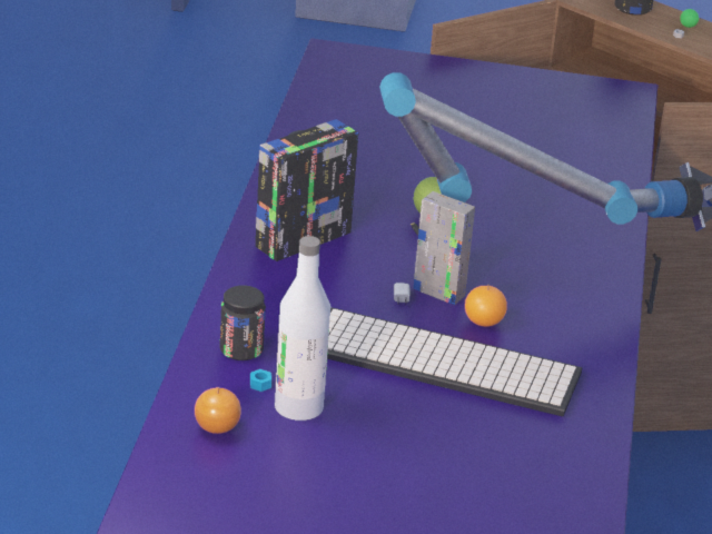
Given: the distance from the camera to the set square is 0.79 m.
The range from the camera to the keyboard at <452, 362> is 3.18 m.
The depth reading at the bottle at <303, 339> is 2.96 m.
